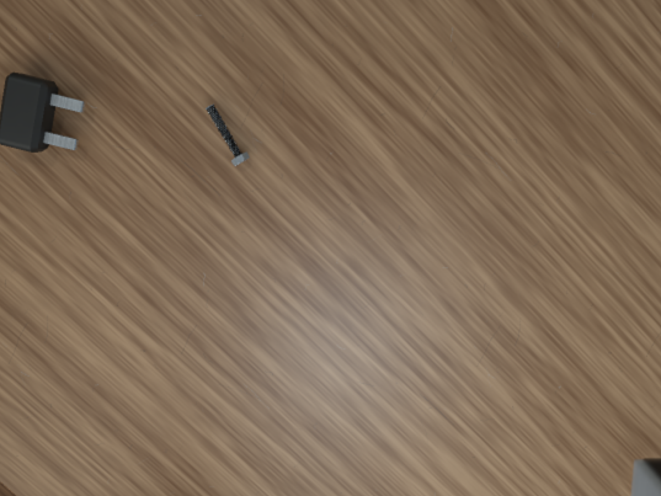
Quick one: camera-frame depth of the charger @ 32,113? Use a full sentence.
The distance from the camera to the charger @ 32,113 is 36.6 centimetres.
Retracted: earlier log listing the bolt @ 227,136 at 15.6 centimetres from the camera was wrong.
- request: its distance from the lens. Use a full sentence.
The camera sees the bolt @ 227,136 at a depth of 38 centimetres.
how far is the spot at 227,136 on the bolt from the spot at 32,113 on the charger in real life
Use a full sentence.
The straight-line distance between the spot at 32,113 on the charger and the spot at 227,136 on the bolt is 10.7 centimetres.
